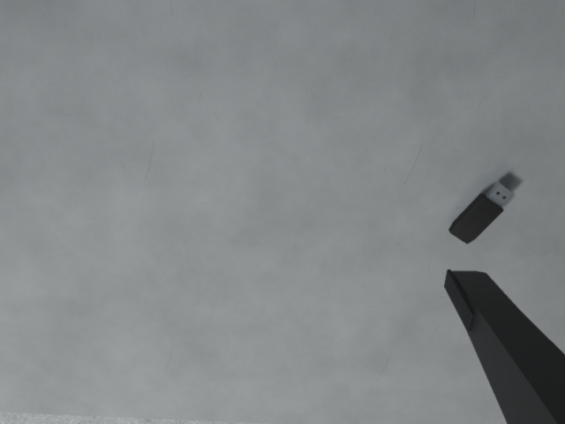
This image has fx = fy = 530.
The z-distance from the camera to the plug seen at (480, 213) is 349 mm.
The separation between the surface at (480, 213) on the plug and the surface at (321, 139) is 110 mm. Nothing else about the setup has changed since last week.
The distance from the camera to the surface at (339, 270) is 363 mm.
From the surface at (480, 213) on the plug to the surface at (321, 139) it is 110 mm.
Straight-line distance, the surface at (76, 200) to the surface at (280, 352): 185 mm.
